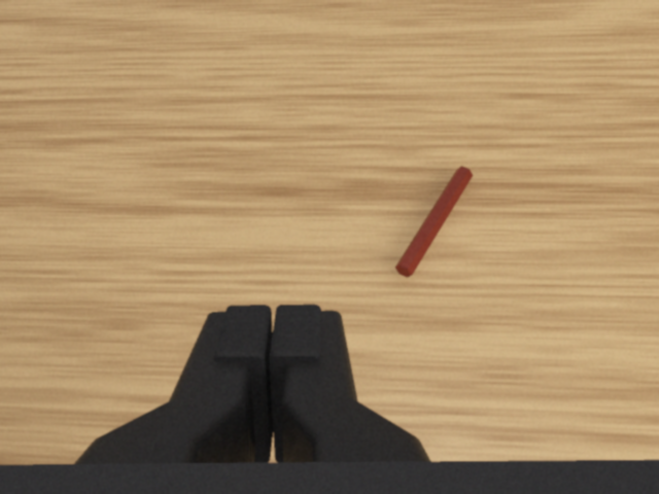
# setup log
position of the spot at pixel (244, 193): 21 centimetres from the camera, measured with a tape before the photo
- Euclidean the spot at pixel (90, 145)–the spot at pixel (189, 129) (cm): 3.2
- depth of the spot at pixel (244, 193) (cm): 21
